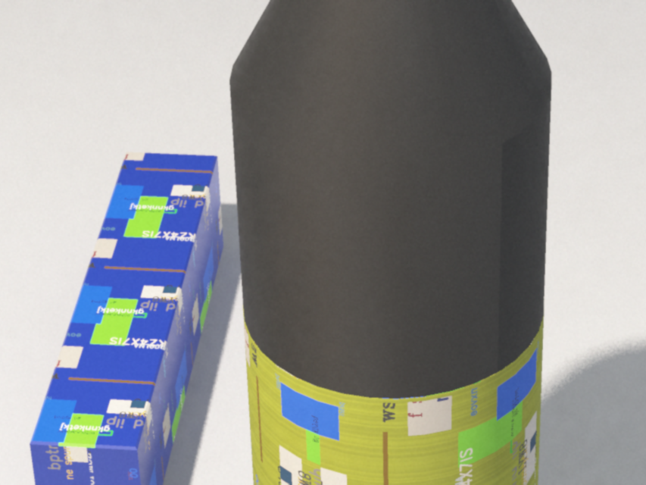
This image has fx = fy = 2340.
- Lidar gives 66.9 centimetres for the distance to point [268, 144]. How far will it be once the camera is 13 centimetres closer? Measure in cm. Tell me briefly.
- It works out to 53.9 centimetres.
